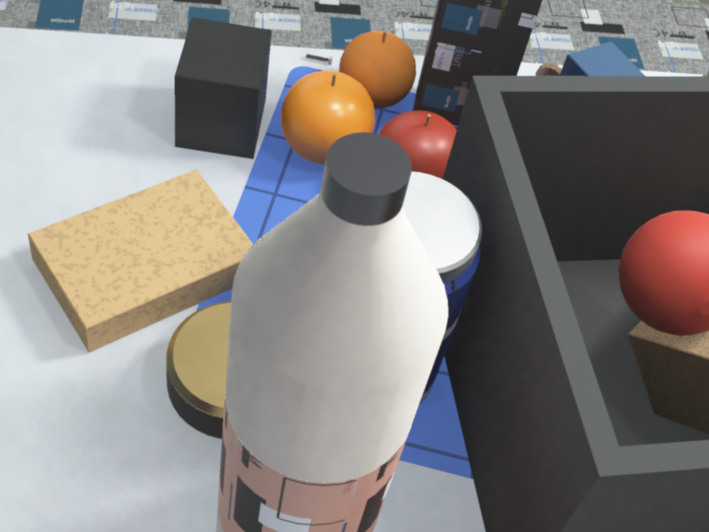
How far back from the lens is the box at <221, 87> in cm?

71.7 cm

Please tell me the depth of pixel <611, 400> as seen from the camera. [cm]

67.5 cm

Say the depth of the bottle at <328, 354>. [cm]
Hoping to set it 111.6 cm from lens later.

37.8 cm

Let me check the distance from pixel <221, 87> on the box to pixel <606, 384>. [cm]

33.5 cm

